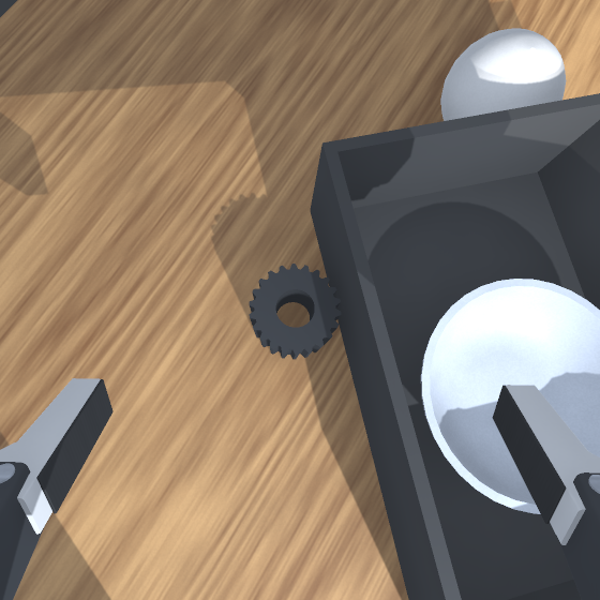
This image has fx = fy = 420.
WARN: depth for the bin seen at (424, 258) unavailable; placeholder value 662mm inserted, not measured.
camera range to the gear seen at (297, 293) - 166mm
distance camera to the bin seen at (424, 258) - 188mm
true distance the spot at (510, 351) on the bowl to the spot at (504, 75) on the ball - 110mm
